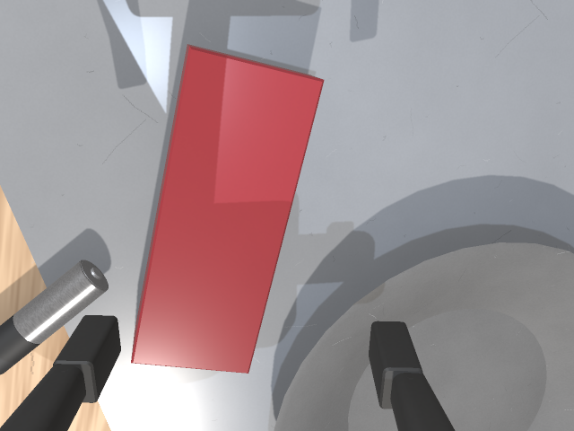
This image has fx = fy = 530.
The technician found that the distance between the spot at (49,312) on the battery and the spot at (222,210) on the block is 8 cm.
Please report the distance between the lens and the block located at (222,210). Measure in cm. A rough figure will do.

20 cm from the camera.

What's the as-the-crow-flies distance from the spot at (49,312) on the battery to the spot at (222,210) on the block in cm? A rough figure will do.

Straight line: 8 cm.

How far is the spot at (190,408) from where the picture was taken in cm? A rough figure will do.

The depth is 26 cm.

